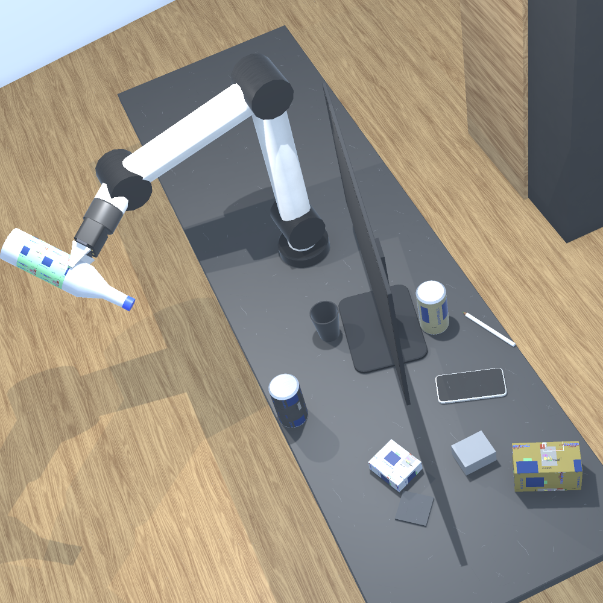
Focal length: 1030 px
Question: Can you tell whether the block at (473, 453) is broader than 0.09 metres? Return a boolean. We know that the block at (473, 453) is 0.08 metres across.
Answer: False

